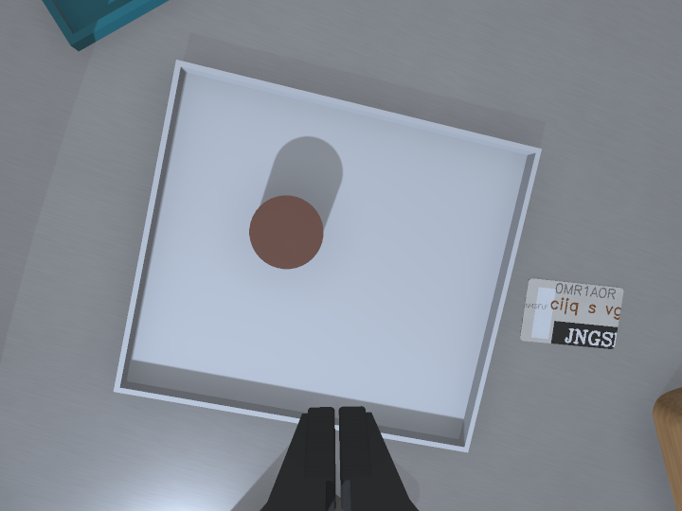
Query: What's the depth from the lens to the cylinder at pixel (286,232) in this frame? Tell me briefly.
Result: That's 34.6 cm.
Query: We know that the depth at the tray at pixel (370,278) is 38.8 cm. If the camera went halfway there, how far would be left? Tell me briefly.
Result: It works out to 19.4 cm.
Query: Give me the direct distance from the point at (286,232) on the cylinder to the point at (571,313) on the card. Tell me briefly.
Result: It comes to 25.4 cm.
